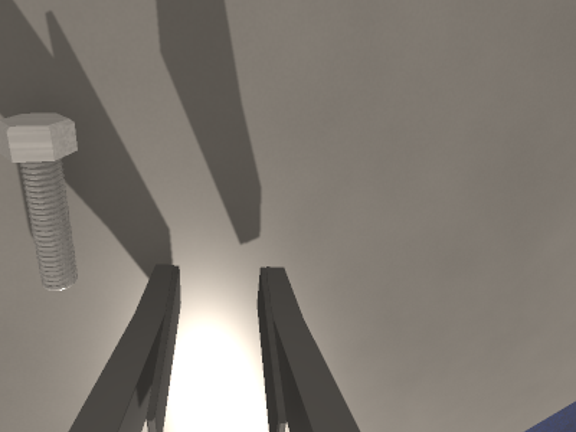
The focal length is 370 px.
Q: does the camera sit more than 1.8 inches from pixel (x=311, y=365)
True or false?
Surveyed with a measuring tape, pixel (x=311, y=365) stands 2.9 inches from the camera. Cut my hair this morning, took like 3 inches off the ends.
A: True
